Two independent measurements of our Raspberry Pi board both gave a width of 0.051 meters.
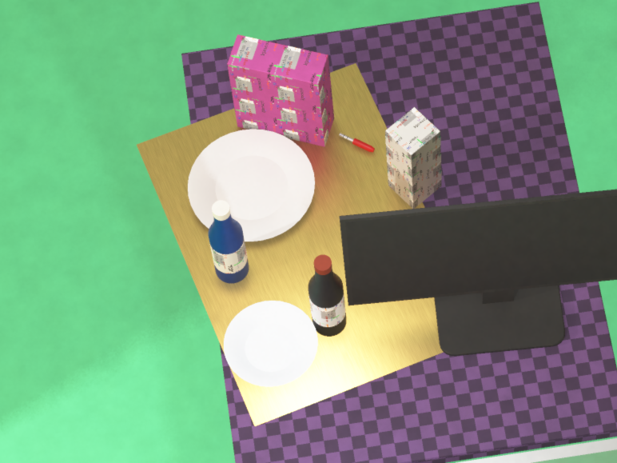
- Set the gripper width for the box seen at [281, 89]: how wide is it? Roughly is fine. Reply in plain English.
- Around 0.2 meters, I'd say.
